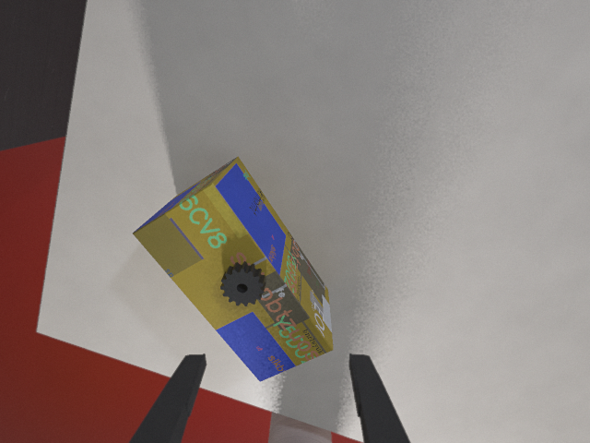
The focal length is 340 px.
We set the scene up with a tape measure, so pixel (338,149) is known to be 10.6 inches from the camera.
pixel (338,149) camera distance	10.6 inches
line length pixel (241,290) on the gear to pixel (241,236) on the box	1.4 inches
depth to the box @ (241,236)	8.4 inches
